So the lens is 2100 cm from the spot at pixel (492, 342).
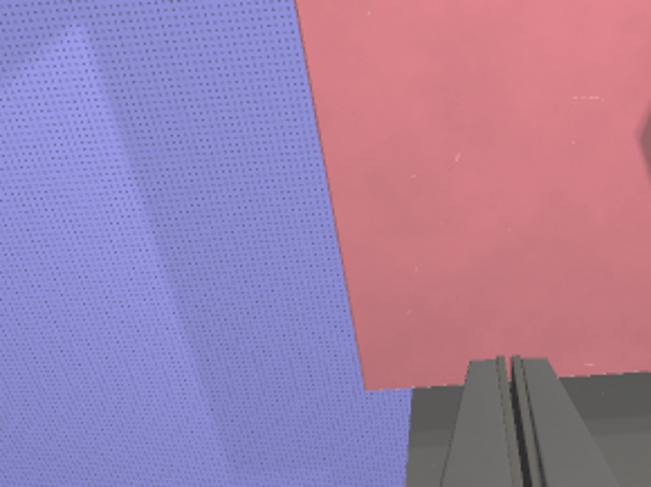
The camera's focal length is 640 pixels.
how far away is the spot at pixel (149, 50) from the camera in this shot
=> 121.8 cm
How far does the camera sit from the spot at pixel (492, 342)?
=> I think there's been a mix-up: it looks like 43.8 cm, not 2100 cm.
